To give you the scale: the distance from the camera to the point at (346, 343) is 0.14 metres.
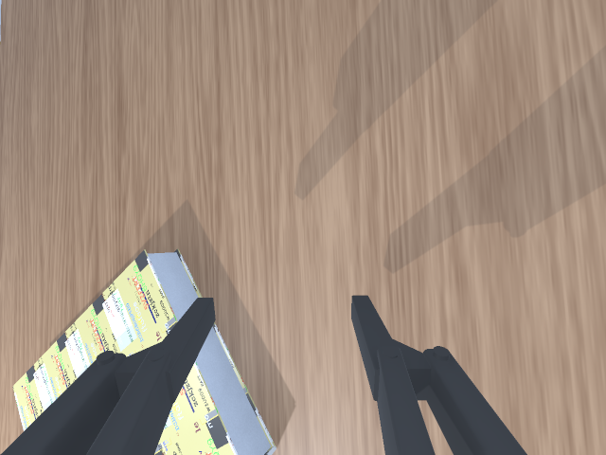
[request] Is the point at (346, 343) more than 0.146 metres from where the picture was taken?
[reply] no
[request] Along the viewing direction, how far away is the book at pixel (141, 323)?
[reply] ~0.167 metres
